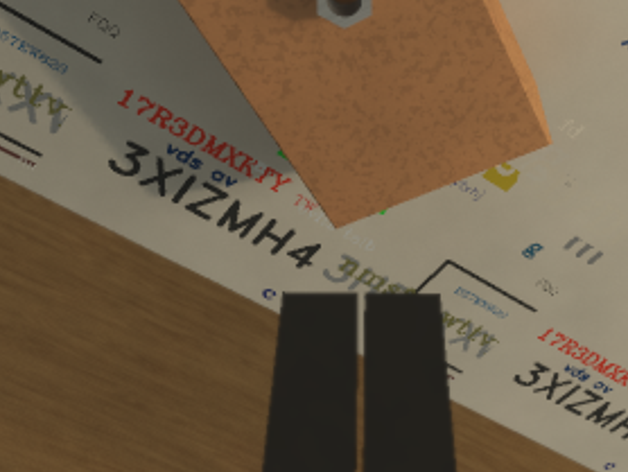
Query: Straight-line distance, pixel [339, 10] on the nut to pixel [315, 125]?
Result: 0.037 meters.
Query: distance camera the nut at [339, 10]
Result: 0.226 meters.
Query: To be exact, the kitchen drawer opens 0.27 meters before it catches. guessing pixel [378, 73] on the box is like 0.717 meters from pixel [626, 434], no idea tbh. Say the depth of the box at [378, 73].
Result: 0.241 meters.
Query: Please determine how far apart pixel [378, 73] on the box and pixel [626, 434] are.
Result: 0.223 meters.
